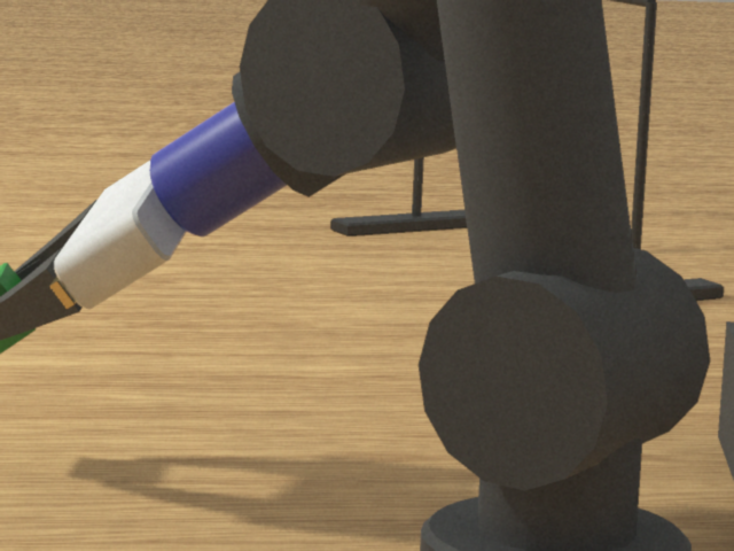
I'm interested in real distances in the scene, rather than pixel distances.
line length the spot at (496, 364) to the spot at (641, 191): 0.77 meters
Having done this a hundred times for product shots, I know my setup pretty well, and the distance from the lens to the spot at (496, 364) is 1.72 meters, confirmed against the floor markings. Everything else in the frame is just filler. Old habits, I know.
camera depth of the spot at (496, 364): 1.72 meters
